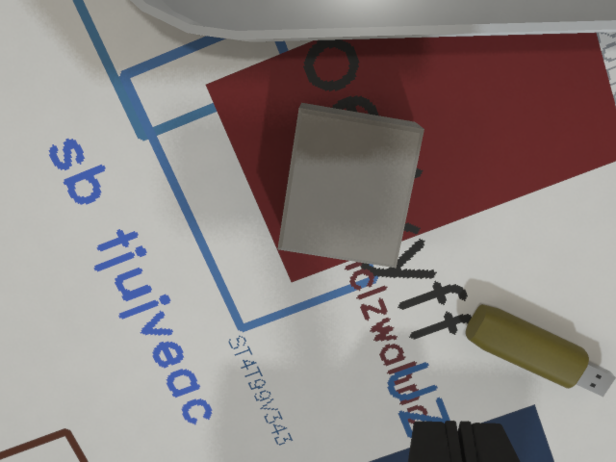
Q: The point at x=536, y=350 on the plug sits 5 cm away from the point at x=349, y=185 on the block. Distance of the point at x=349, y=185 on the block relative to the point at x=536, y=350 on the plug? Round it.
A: 5 cm
